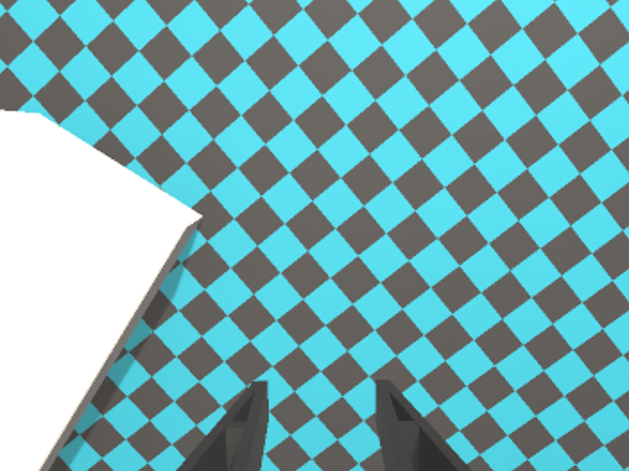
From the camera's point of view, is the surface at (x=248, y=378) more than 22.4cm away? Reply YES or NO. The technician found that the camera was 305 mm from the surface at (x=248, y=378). YES
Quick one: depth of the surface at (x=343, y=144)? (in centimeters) 27.9cm
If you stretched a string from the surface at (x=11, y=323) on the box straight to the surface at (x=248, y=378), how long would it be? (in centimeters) 12.8cm
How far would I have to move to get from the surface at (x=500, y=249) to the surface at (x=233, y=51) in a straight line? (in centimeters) 17.9cm
